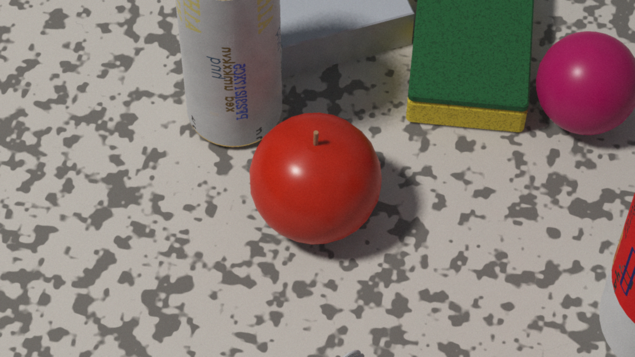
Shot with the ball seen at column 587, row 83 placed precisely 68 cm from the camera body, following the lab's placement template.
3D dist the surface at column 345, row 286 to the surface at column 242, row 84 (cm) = 10
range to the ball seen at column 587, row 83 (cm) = 68
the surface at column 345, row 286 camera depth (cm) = 67
